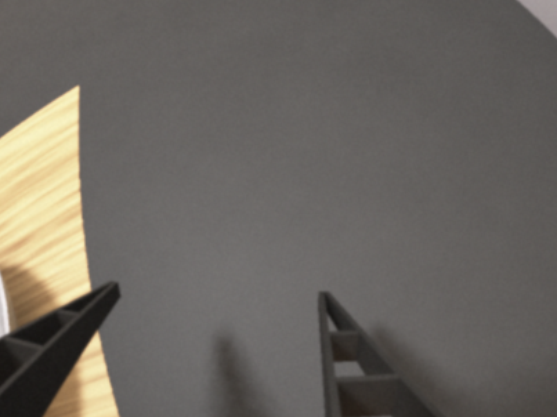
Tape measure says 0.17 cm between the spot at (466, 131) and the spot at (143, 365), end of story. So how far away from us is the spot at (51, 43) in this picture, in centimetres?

Around 37 cm

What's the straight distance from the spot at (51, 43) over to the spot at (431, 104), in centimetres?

Around 42.9 cm

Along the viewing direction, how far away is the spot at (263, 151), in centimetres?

Around 21 cm

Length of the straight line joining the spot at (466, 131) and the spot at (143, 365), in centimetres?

It looks closer to 20.8 cm, so I'd double-check that 0.17 cm.

